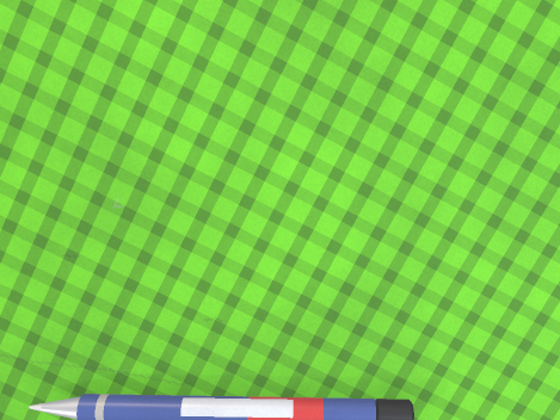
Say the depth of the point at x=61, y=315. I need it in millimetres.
188 millimetres
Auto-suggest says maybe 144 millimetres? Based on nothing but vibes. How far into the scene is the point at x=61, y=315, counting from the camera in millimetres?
188 millimetres
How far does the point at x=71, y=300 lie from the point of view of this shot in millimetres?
187 millimetres
